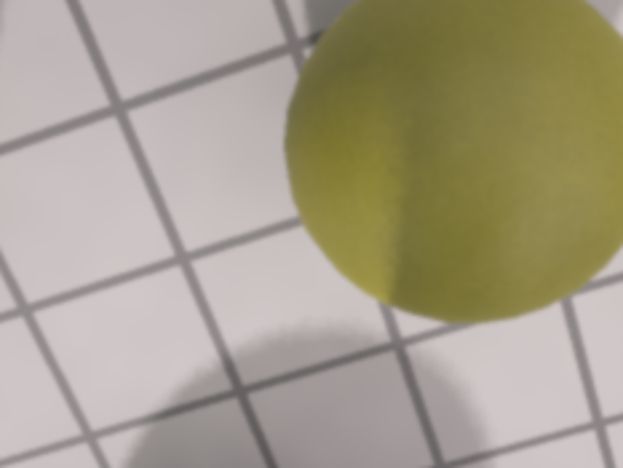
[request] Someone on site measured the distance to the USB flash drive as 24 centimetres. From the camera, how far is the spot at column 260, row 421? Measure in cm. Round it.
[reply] 17 centimetres
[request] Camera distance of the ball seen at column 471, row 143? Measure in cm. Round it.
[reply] 11 centimetres
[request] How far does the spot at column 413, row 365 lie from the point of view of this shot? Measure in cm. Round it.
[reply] 17 centimetres
